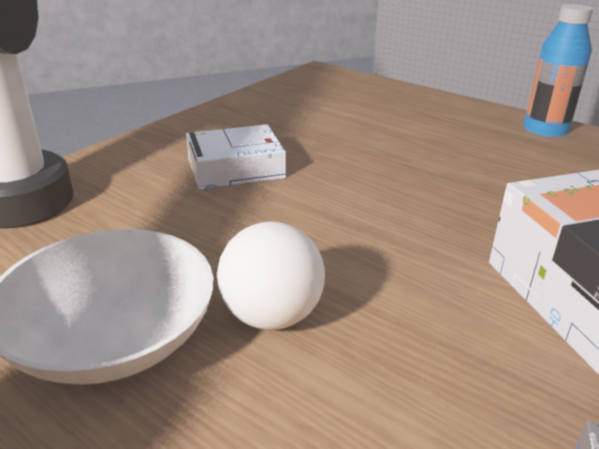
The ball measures 64 millimeters across.
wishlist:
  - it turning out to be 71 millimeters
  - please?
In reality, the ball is 64 millimeters wide.
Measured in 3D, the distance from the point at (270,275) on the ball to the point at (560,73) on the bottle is 436 millimeters.
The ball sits 329 millimeters from the camera.
